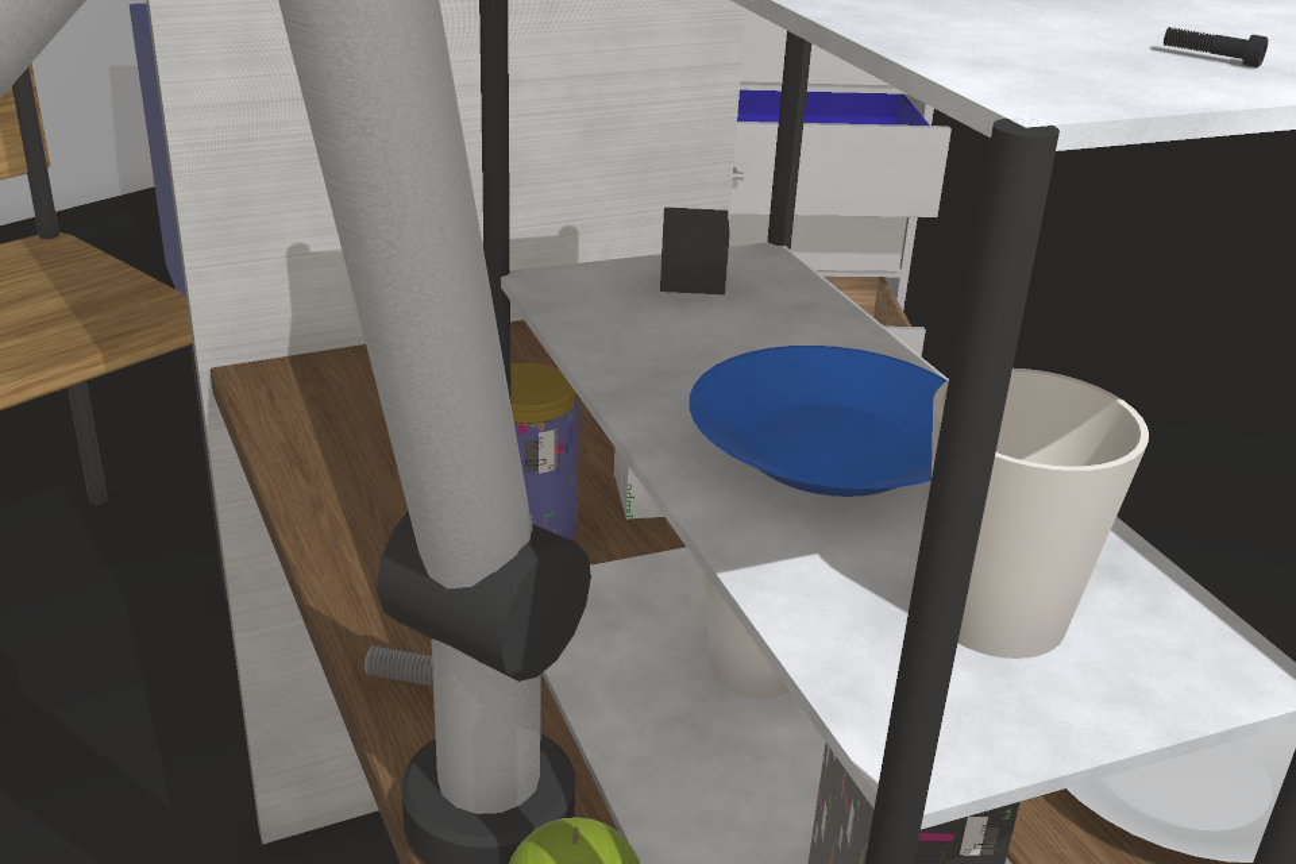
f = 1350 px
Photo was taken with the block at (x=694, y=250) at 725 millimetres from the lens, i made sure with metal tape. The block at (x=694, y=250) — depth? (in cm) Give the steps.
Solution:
Distance from the camera = 72.5 cm (given)
So the depth is 72.5 cm.
